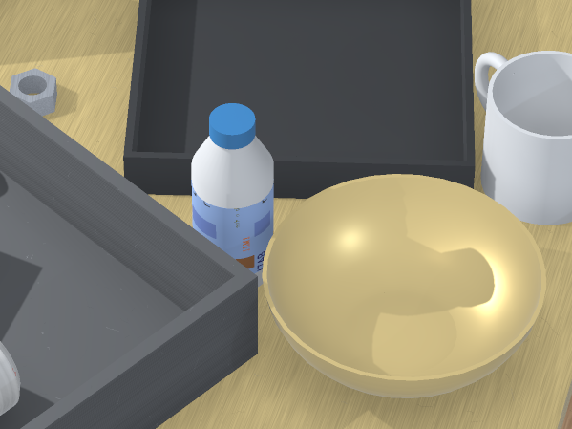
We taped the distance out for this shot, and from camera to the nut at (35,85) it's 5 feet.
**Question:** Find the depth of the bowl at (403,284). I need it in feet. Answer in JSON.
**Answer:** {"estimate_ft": 5}

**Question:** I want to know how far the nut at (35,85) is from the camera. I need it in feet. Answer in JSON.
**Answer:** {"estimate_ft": 5}

